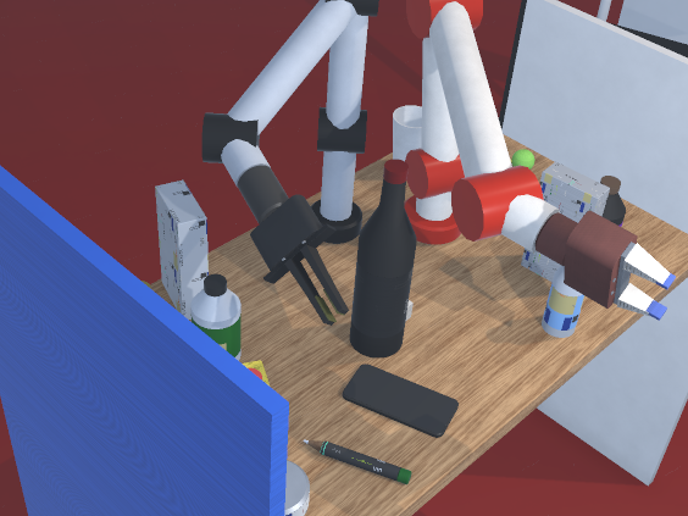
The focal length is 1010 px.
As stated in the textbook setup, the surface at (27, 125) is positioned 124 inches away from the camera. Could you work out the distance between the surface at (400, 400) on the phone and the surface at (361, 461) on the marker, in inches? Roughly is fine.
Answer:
5 inches
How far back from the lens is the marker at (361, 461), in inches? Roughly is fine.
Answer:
49 inches
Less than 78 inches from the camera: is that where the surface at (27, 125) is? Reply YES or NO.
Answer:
NO
